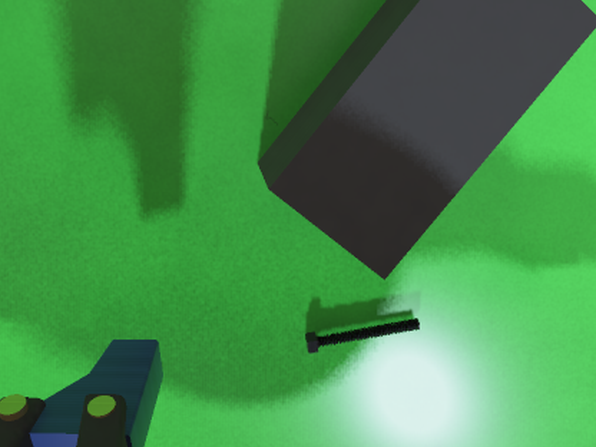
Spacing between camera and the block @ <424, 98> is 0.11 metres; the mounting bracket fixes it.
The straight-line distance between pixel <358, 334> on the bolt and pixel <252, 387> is 0.03 metres.
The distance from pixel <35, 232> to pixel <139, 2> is 0.056 metres.
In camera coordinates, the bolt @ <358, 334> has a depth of 0.155 metres.
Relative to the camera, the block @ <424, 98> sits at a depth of 0.11 metres.
